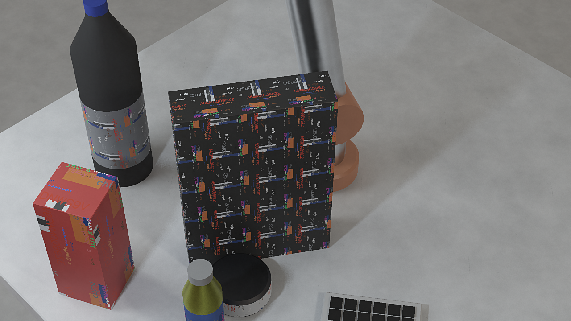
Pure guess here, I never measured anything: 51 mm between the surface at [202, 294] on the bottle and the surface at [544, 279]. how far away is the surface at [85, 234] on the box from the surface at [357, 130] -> 411 mm
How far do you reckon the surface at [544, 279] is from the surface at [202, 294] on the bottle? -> 481 mm
